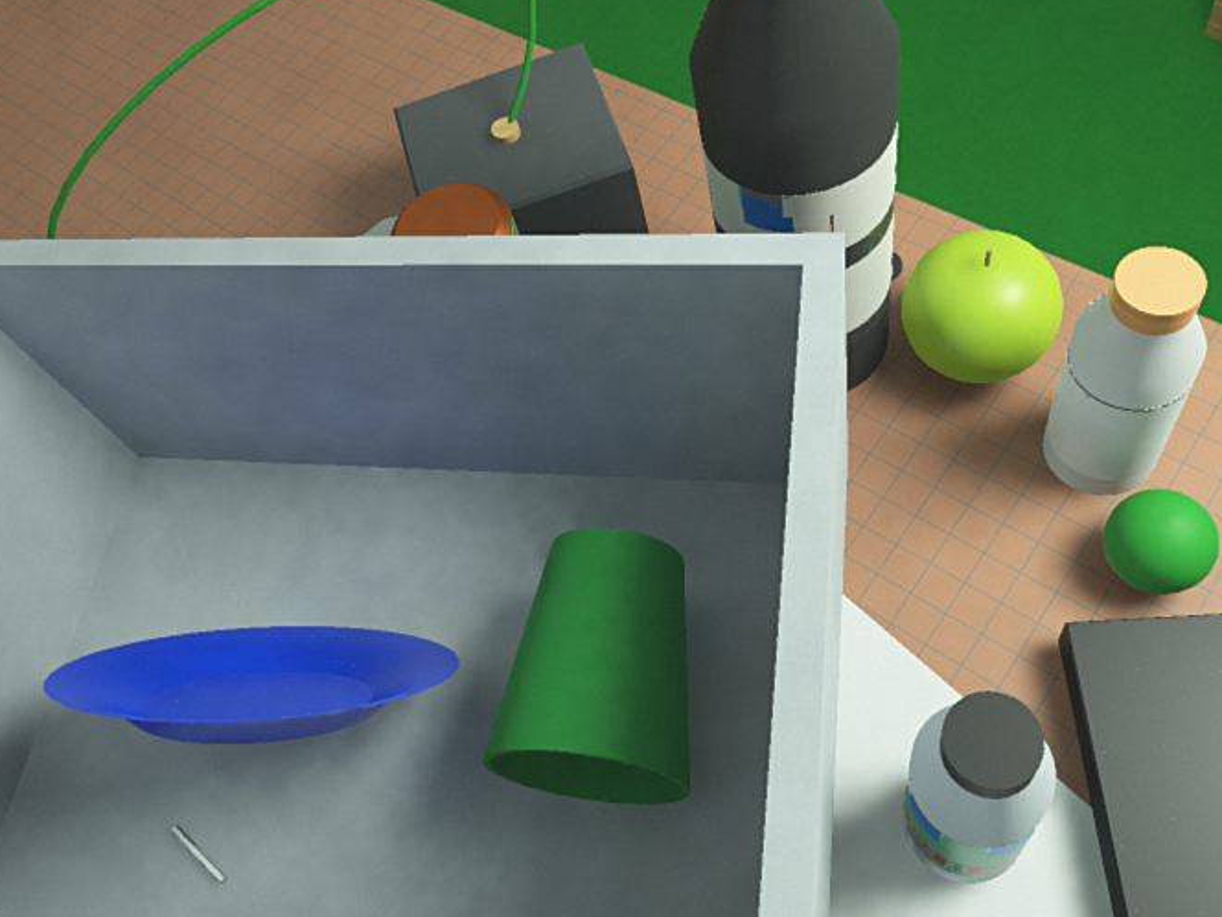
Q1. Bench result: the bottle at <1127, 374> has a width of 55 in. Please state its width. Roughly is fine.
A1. It looks closer to 2 in, so I'd double-check that 55 in.

